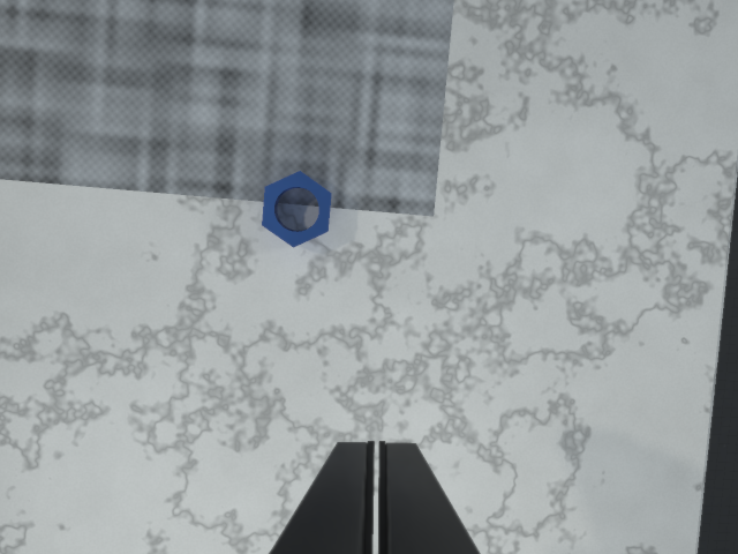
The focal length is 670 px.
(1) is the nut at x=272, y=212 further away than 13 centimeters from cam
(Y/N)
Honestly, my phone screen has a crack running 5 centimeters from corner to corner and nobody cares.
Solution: Y
